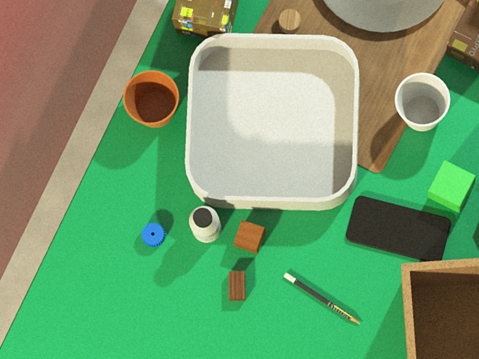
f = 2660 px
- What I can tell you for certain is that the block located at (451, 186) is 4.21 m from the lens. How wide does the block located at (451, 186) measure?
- 0.06 m.
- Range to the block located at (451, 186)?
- 4.21 m.
